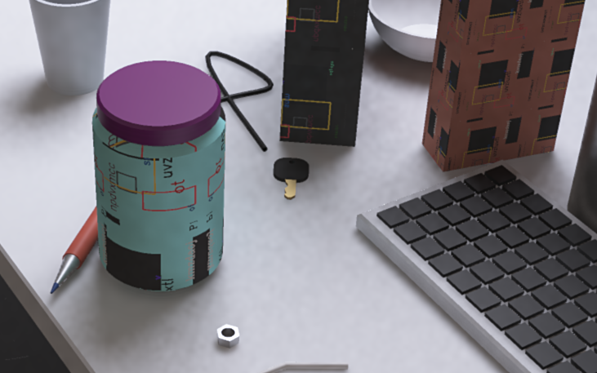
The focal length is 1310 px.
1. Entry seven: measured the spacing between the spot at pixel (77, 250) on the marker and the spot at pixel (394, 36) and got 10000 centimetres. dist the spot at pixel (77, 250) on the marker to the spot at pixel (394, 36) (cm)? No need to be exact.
I think there's been a mix-up: it looks like 34 centimetres, not 10000 centimetres.
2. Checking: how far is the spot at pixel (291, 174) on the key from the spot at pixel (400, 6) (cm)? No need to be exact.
24 centimetres.
